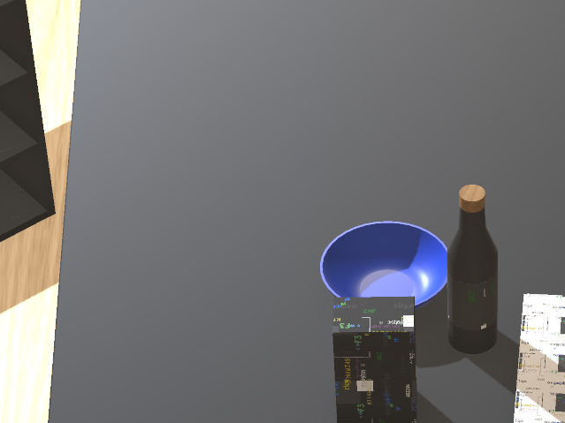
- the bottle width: 0.06 m
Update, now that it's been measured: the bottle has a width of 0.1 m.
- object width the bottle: 0.1 m
